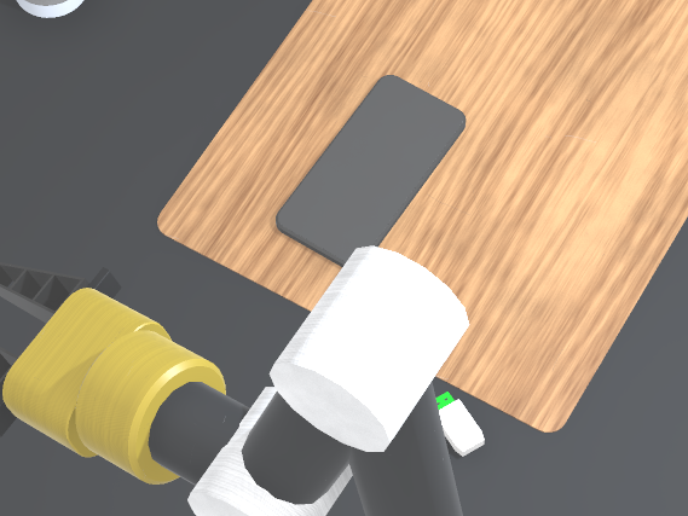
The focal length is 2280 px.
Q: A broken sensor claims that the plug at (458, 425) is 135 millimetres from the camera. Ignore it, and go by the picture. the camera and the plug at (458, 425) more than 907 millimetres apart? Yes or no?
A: yes
